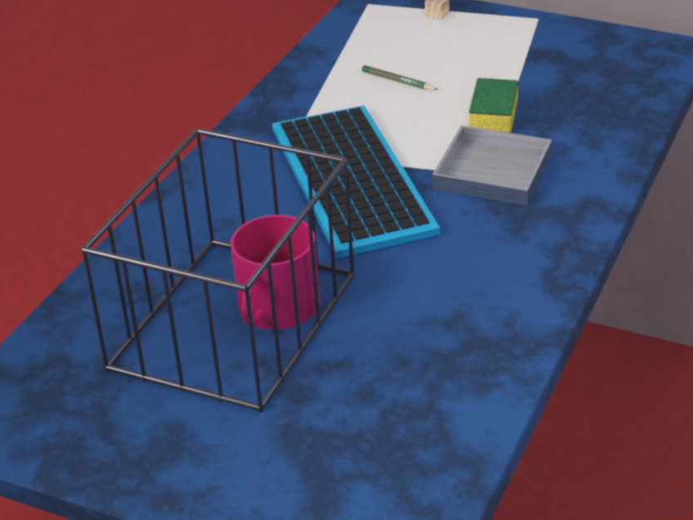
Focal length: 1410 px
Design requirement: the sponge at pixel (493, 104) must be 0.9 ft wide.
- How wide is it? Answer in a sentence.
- The width across the sponge at pixel (493, 104) works out to 0.2 ft.
